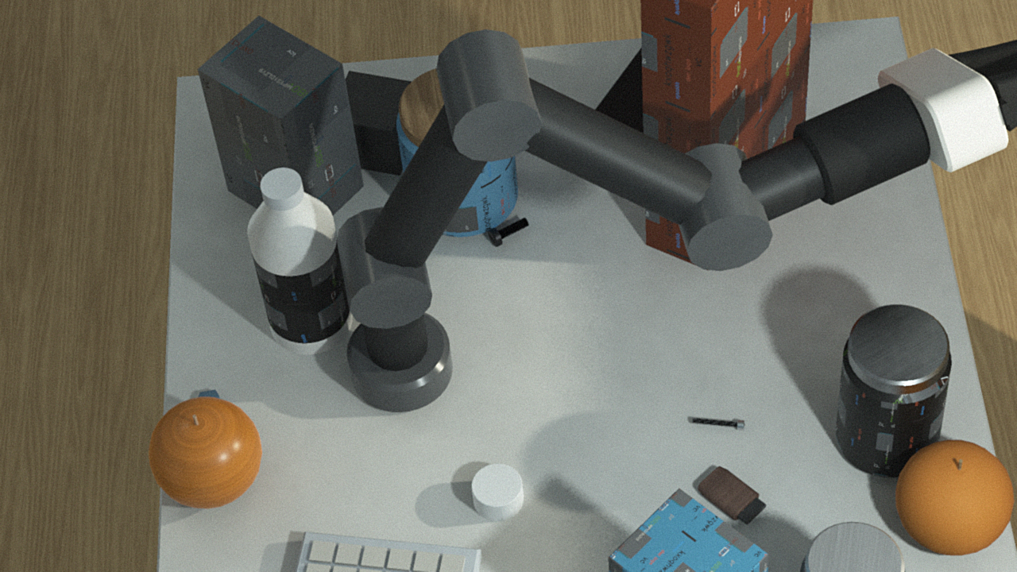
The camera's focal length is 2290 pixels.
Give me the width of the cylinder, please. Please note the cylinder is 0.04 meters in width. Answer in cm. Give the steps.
Actual span: about 4.0 cm (given)
There's nothing to calculate: the width is 4.0 cm.
